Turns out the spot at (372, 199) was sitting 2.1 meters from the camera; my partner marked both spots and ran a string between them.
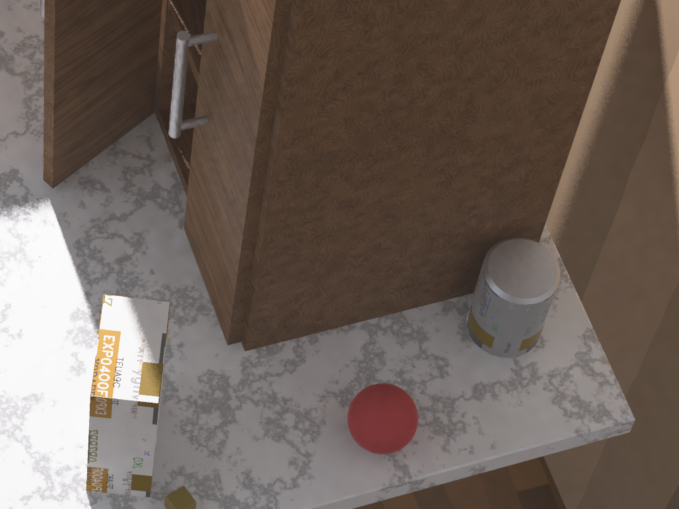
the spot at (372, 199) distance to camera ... 2.1 meters.
